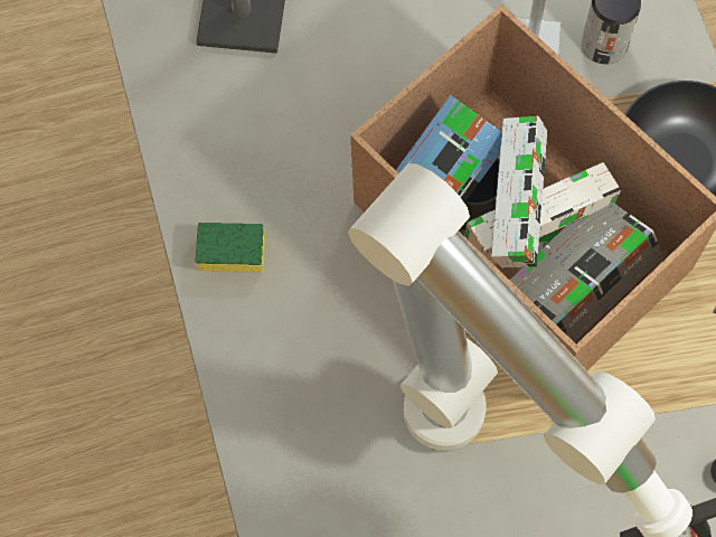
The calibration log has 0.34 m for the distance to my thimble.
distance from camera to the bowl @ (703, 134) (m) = 2.07
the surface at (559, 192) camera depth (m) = 1.91
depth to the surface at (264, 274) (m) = 2.03
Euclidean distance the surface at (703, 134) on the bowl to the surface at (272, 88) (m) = 0.6
